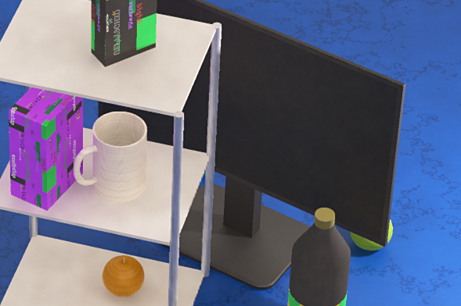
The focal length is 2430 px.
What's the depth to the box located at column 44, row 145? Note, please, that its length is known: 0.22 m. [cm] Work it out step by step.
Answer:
Actual size = 22.0 cm, as given
Endpoints: (45, 90), (45, 209)
Size in the image = 209 - 90 = 119 px
Distance from the camera = focal length · actual size / size in the image = 2430 · 22.0 / 119 = 449.2 cm
